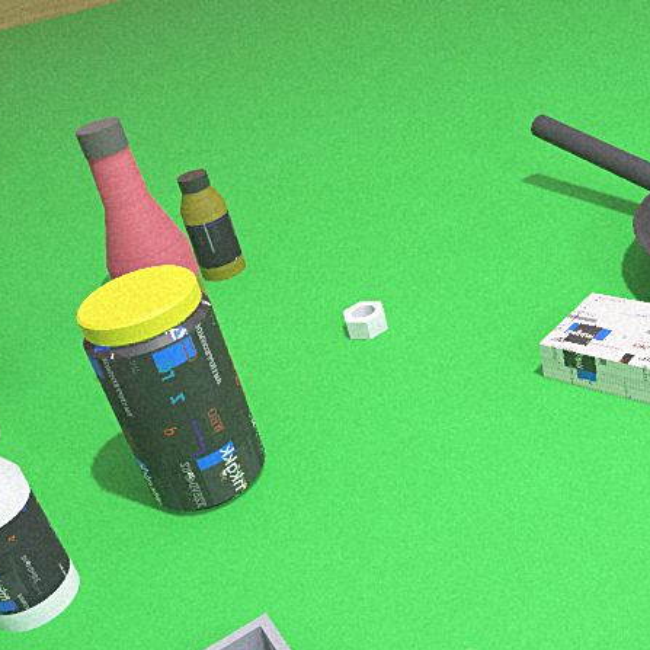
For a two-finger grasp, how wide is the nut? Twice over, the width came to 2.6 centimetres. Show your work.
True size ~ 2.6 cm (as stated)
Answer: 2.6 cm
